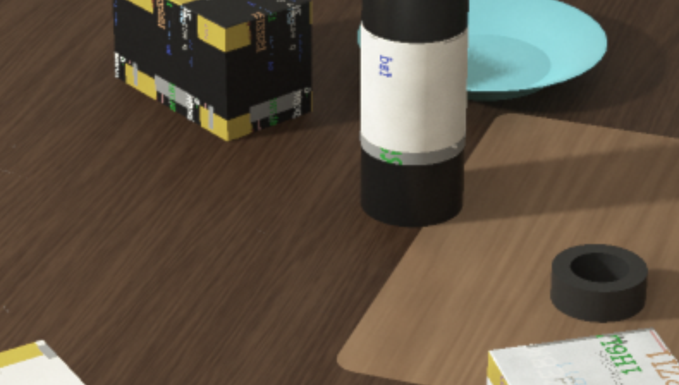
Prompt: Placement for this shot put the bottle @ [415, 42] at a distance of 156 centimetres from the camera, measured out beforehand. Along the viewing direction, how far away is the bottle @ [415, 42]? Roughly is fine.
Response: I'll go with the given 156 centimetres.

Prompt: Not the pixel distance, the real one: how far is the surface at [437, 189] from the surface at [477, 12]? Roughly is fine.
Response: It comes to 34 centimetres.

